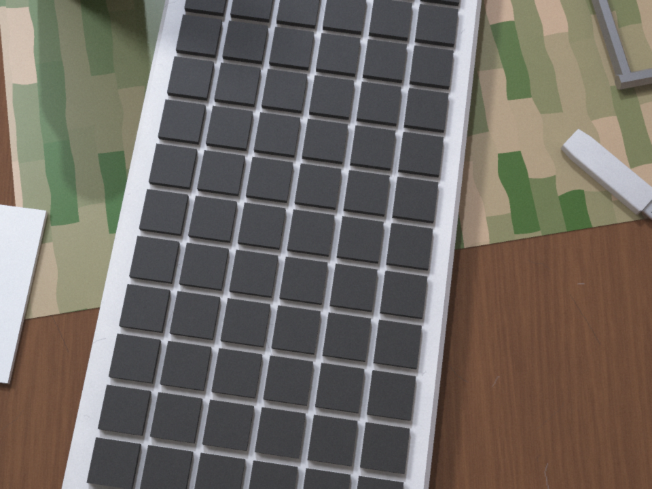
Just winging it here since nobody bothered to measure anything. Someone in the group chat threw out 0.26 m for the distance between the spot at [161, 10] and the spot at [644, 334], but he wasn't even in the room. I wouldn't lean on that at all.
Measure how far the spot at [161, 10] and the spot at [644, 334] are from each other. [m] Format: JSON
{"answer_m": 0.239}
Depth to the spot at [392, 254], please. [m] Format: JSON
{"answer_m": 0.36}
